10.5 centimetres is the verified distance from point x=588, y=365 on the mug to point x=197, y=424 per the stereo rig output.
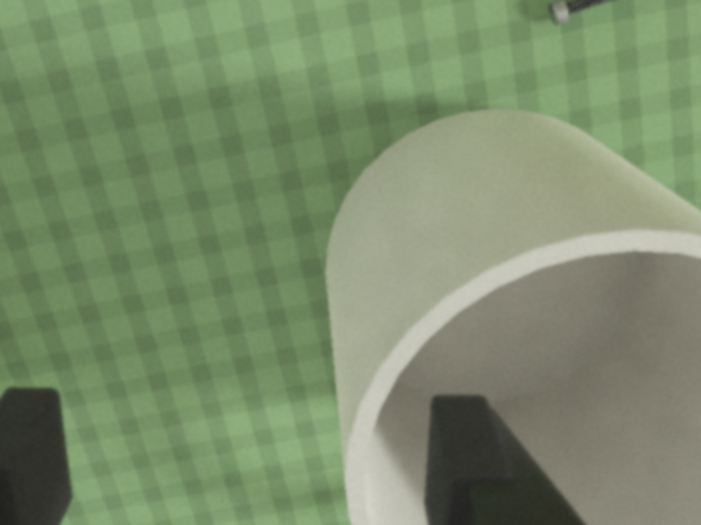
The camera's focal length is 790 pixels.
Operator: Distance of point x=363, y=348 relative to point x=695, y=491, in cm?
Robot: 7.8 centimetres
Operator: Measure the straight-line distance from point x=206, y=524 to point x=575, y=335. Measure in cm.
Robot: 11.7 centimetres
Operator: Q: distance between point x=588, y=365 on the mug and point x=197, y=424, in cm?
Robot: 10.5 centimetres
